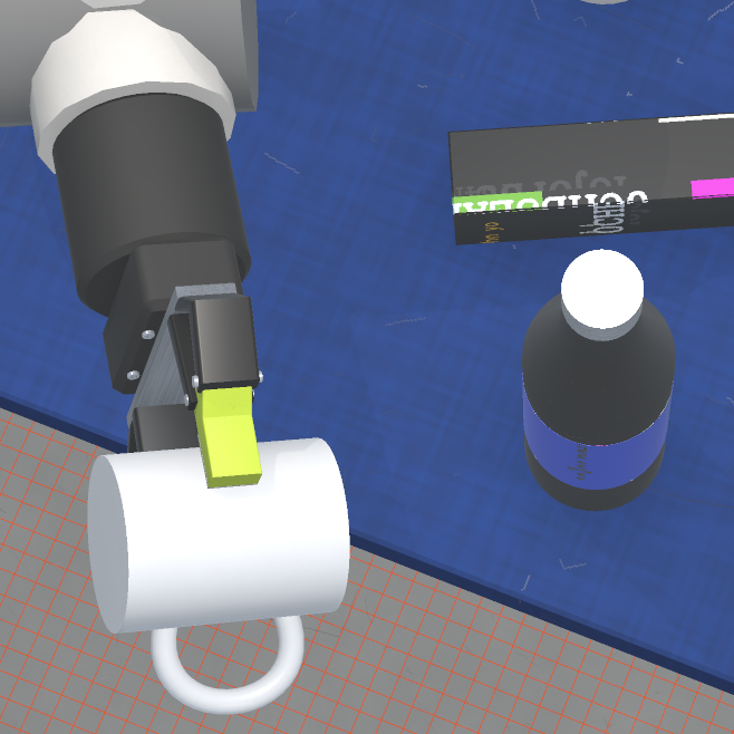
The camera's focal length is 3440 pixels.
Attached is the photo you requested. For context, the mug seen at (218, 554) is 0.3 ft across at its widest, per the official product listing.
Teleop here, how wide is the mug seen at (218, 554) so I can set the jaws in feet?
0.3
